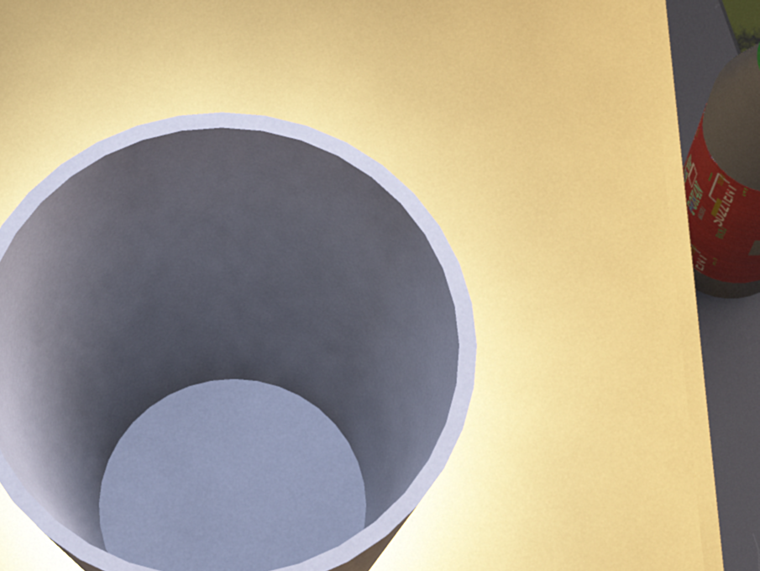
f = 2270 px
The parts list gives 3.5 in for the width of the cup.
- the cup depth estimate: 19 in
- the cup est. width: 3.5 in
